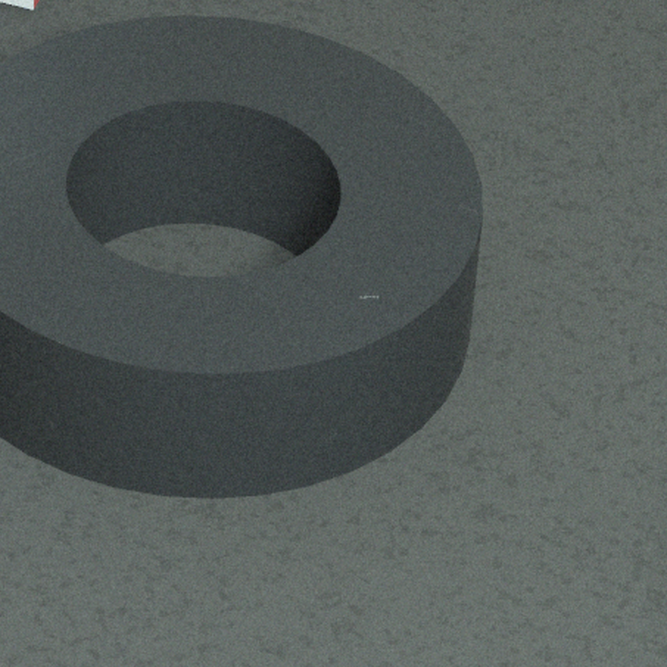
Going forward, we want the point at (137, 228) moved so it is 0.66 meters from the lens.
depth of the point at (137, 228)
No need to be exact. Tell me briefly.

Looks like 0.59 meters.

